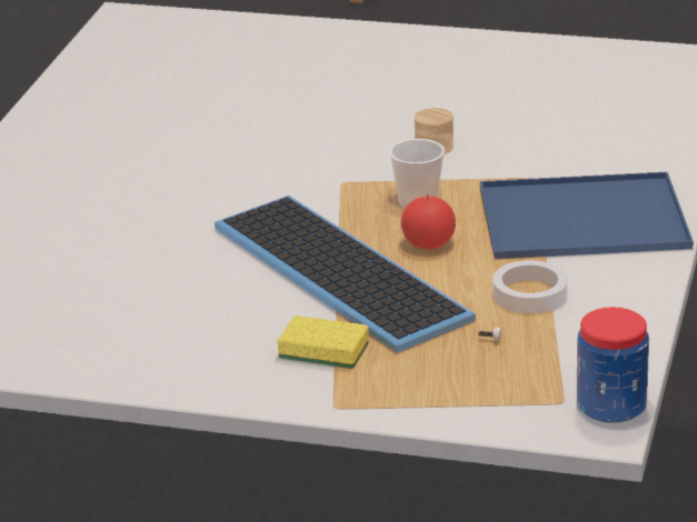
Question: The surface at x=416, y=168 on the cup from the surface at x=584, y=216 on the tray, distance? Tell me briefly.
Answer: Roughly 0.25 meters.

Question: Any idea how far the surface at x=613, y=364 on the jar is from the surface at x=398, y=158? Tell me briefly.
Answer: My estimate is 0.66 meters.

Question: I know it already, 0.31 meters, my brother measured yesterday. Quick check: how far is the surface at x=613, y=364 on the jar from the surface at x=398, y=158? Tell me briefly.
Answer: You said it's 0.31 meters.

